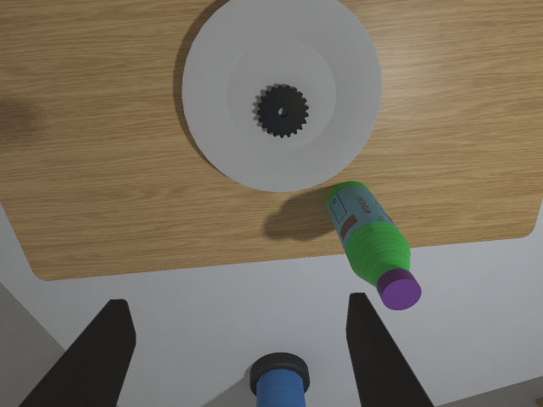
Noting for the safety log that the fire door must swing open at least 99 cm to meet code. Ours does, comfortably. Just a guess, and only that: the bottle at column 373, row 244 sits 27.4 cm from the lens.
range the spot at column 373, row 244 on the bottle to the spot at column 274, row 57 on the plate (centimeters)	20
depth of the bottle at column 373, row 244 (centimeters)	28.9
